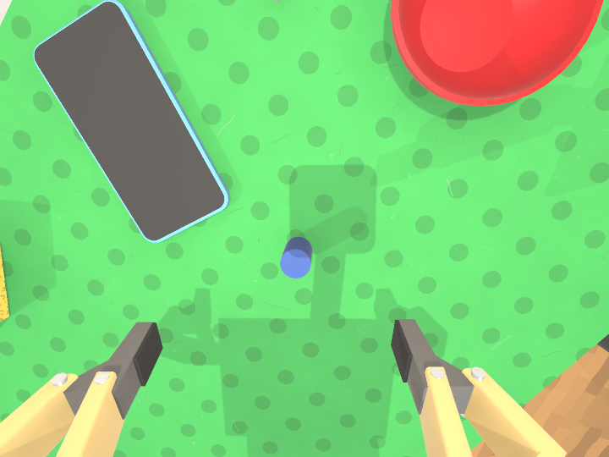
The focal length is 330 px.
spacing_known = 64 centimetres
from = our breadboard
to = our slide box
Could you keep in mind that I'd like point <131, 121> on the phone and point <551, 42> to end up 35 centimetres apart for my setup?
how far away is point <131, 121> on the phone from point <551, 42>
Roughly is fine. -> 25 centimetres.
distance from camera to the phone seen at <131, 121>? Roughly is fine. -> 21 centimetres.
